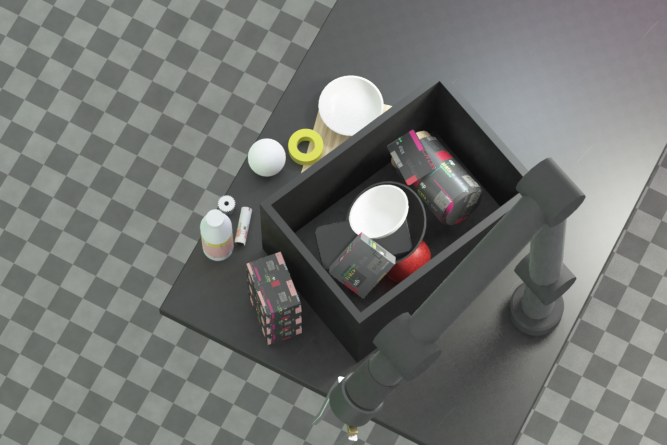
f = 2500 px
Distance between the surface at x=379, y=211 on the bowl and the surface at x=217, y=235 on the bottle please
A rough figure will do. 1ft
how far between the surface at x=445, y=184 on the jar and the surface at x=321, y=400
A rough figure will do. 3ft
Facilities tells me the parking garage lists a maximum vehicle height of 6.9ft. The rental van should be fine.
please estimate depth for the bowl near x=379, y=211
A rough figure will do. 14ft
